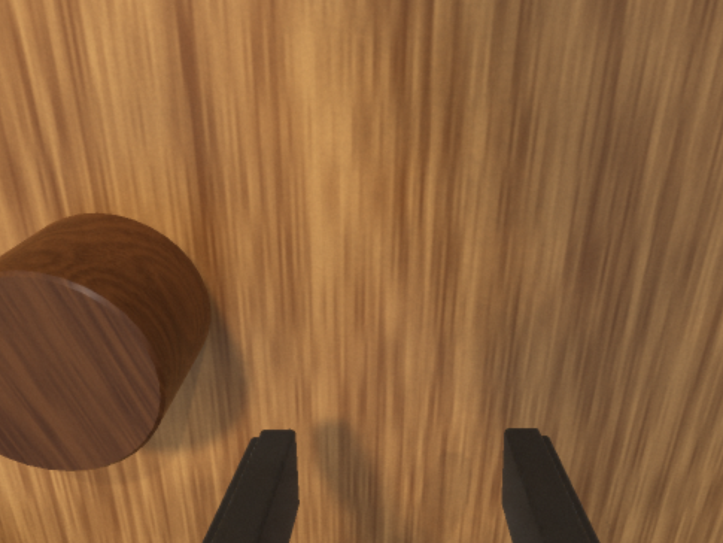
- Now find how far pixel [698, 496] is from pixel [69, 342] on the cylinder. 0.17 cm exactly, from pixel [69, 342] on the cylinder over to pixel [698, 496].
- Roughly 0.166 metres. The 0.17 cm figure must have the wrong number or unit.
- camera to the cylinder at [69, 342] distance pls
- The camera is 0.116 metres from the cylinder at [69, 342].
